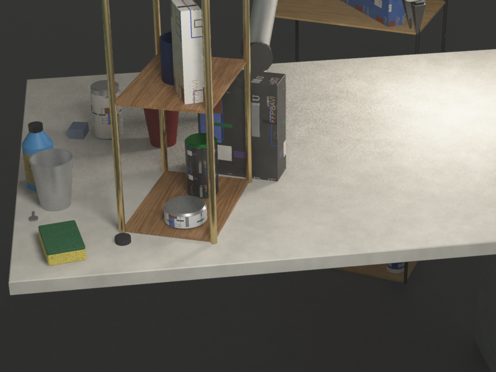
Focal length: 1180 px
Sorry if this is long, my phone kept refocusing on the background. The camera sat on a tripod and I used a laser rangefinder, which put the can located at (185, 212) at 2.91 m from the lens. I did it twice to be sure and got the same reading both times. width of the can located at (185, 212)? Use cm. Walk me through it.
Distance from the camera ≈ 291.0 cm (given)
Endpoints: (164, 213), (206, 211)
Size in pixels = √((206 - 164)² + (213 - 211)²) = 42 px
Real size = distance from the camera × size in pixels / focal length = 291.0 × 42 / 1180 = 10.4 cm
